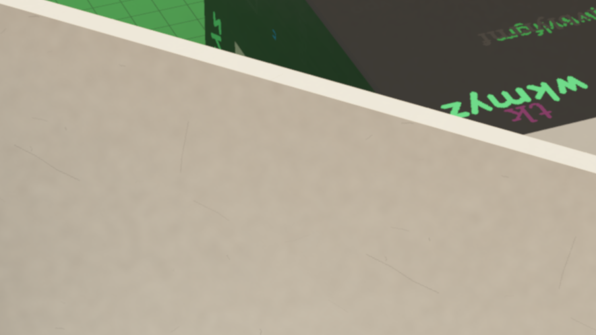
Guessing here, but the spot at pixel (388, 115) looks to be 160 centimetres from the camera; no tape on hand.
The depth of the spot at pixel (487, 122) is 48.8 centimetres.
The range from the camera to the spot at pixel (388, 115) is 40.5 centimetres.
